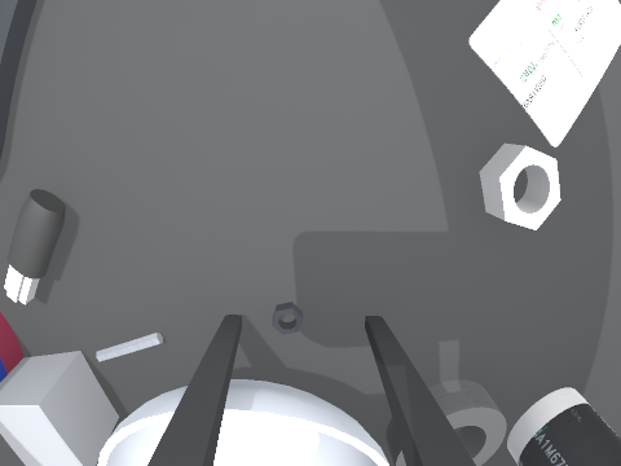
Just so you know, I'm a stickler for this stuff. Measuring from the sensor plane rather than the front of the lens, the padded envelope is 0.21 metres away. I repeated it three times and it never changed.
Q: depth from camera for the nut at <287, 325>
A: It's about 0.126 metres away.
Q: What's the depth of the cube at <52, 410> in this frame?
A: Roughly 0.096 metres from the viewpoint.
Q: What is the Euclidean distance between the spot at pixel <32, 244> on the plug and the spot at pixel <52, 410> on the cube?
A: I get 0.06 metres.
